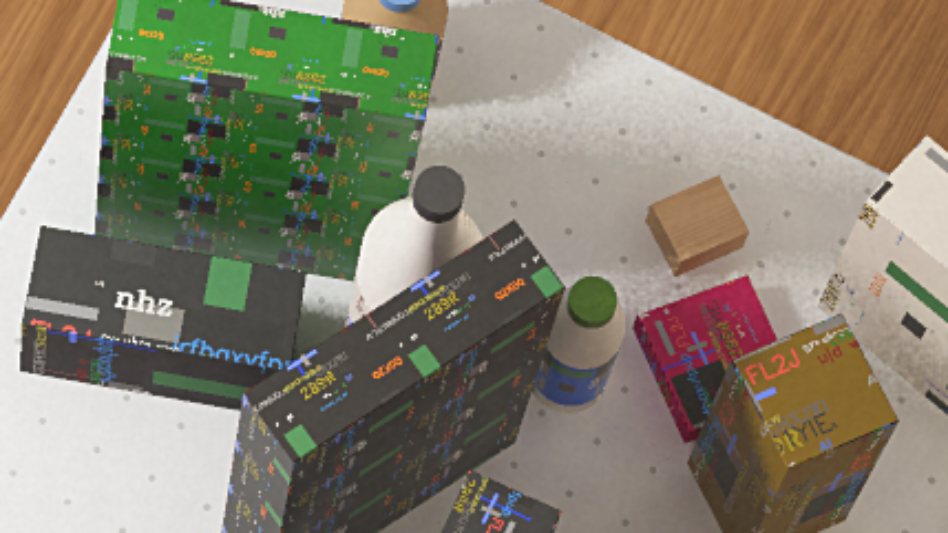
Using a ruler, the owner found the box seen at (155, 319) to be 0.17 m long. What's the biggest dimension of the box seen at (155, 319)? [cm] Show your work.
Physical span = 17.0 cm (as stated)
There's nothing to calculate: the length is 17.0 cm.
